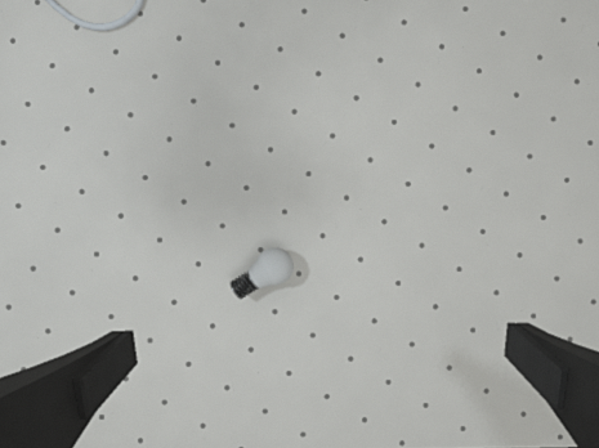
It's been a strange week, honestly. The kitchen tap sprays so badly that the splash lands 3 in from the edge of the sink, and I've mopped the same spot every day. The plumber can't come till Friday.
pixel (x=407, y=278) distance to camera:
12 in
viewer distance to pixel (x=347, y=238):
12 in
